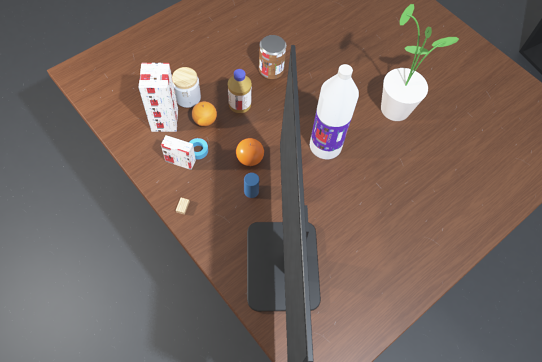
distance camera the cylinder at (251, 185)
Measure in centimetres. 124.3 cm
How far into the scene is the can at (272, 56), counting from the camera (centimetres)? 139.5 cm
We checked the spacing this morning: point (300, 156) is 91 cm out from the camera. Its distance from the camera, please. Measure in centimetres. 91 cm
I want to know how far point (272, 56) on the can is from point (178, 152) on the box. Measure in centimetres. 40.6 cm
